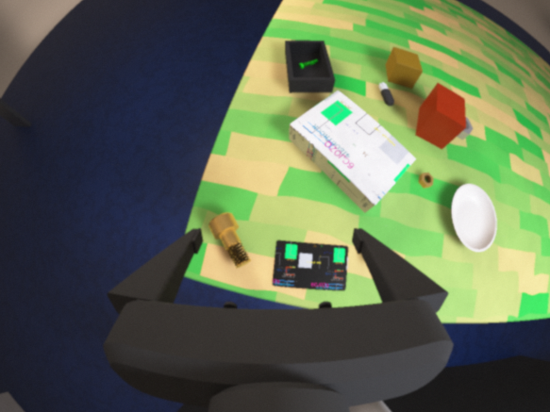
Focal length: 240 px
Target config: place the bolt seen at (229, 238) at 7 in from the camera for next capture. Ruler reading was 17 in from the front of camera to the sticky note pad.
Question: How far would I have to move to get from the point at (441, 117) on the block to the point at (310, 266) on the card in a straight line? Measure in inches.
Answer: 10.3 in.

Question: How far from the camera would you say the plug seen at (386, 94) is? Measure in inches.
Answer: 12.5 in.

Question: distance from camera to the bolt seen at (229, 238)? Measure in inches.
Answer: 10 in.

